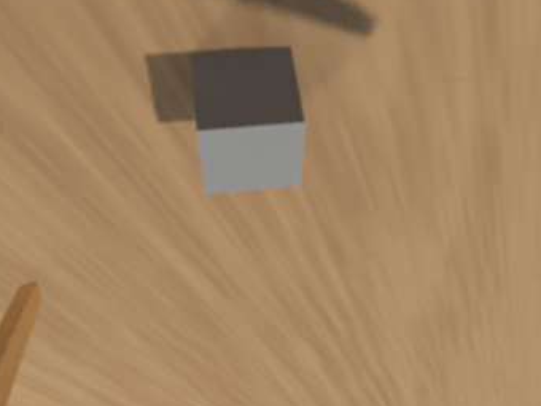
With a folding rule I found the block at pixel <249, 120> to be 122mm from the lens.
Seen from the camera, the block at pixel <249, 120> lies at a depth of 122mm.
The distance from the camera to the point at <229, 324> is 223mm.
